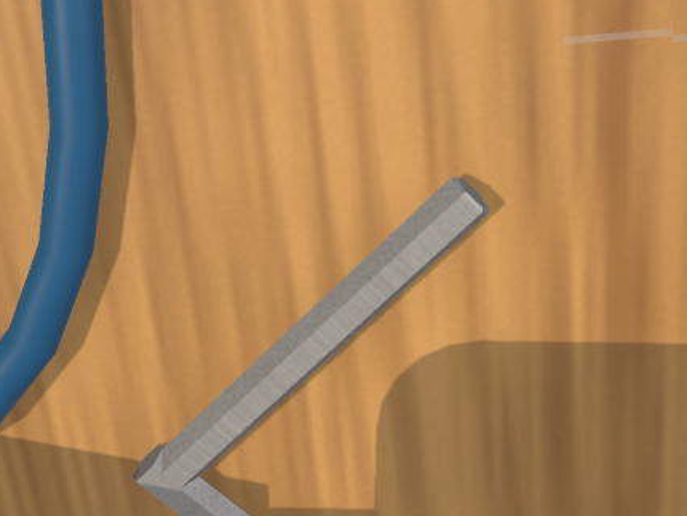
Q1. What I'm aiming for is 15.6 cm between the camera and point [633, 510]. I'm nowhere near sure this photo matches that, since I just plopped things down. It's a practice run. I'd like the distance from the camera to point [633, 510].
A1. It's 13.2 cm away.

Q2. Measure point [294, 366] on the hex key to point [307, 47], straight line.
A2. I get 3.5 cm.

